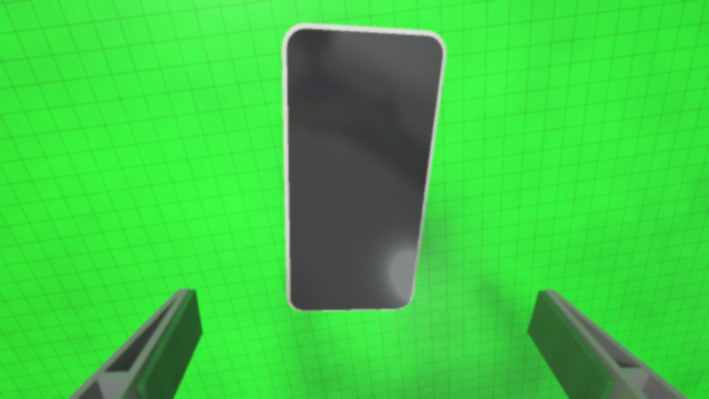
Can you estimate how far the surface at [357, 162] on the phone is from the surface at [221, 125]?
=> approx 2.7 in
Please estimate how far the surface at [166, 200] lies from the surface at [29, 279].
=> Roughly 3.6 in.
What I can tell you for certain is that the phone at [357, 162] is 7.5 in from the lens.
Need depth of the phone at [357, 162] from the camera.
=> Based on your figure, 7.5 in.
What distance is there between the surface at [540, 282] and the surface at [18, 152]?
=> It comes to 11.5 in.
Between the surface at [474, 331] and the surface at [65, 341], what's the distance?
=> It comes to 9.8 in.
